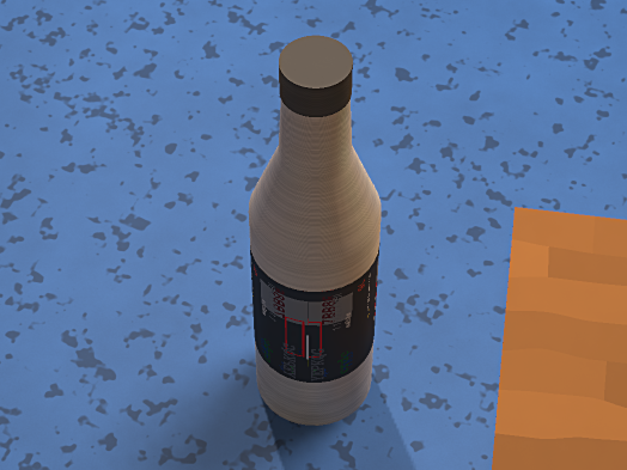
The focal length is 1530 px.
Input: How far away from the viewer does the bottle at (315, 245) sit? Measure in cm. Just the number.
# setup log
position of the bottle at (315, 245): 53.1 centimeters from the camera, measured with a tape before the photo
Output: 53.1
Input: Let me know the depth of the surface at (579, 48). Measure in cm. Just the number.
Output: 75.6
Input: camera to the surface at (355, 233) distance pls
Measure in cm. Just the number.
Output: 53.4
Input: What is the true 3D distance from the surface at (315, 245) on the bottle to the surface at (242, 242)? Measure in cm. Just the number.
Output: 15.2
